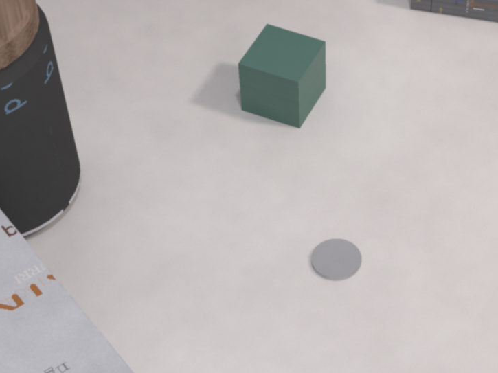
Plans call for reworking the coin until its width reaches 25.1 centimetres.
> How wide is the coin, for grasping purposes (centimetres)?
2.4 centimetres
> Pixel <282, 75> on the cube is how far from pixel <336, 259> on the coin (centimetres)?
10.3 centimetres
